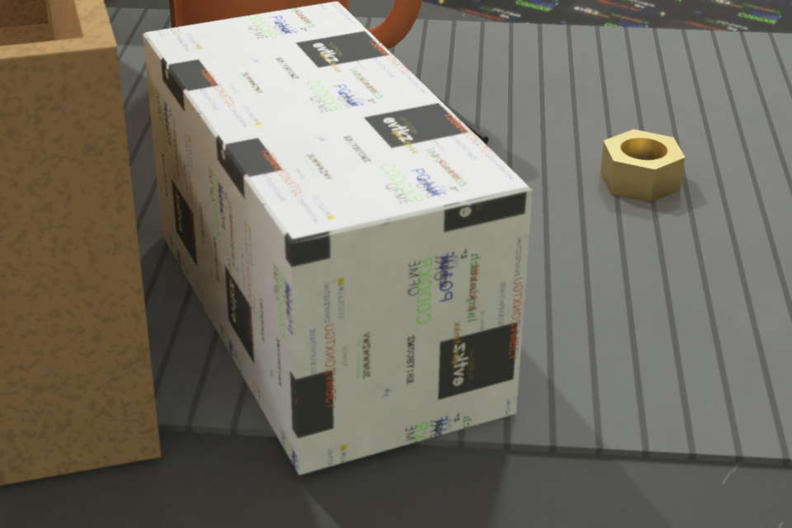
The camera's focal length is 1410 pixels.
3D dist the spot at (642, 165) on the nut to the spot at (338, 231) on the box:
0.183 metres
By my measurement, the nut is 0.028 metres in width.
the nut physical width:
0.028 metres
